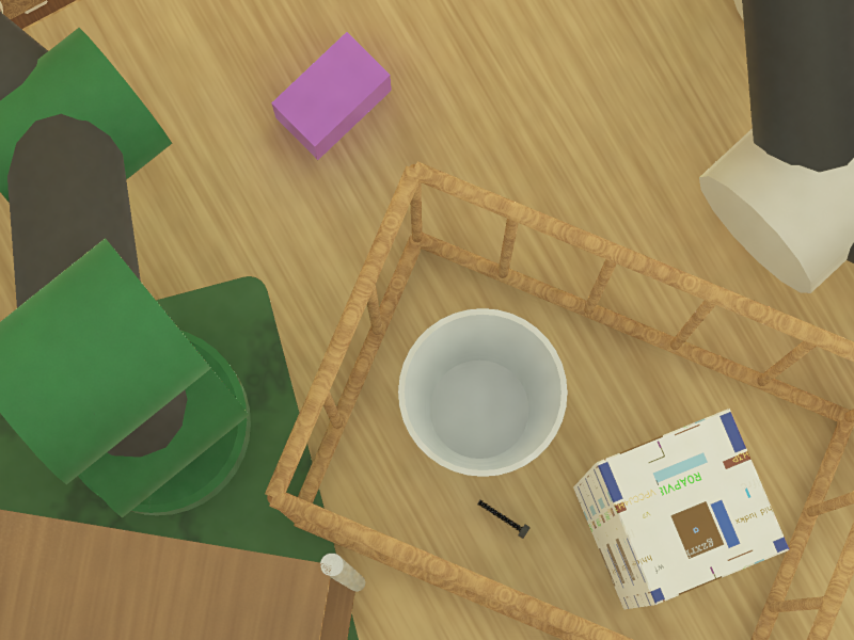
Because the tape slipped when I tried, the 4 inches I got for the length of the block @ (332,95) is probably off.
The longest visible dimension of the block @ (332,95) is 2 inches.
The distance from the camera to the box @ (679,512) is 43 inches.
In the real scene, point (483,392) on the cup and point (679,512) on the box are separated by 8 inches, point to point.
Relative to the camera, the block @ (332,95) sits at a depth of 50 inches.
